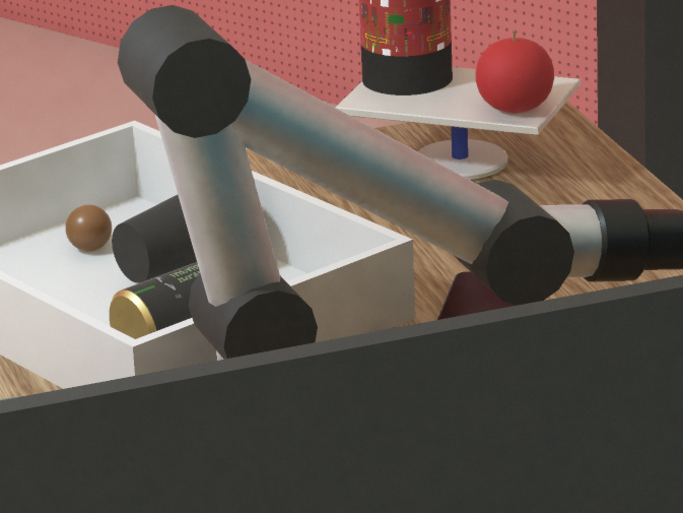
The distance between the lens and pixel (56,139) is 18.8 feet.
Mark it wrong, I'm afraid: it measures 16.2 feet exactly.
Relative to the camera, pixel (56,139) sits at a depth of 16.2 feet.
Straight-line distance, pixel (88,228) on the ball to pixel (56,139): 8.2 feet.
